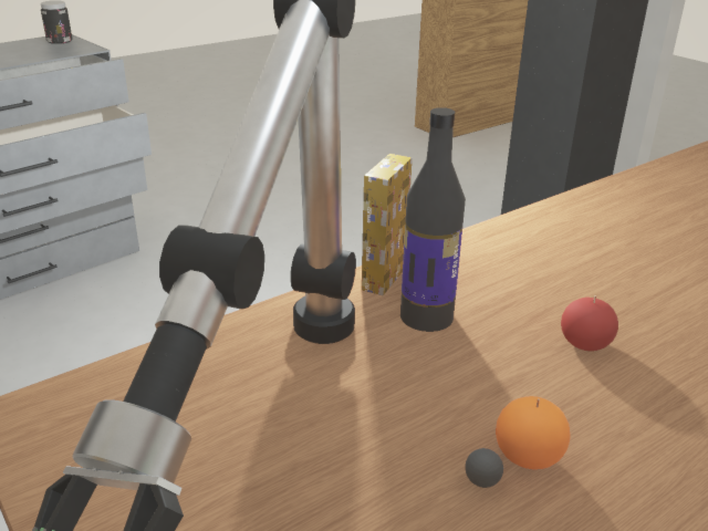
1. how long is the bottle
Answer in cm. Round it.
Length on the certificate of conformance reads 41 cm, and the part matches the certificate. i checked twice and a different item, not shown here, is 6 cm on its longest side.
The span of the bottle along its longest direction is 41 cm.
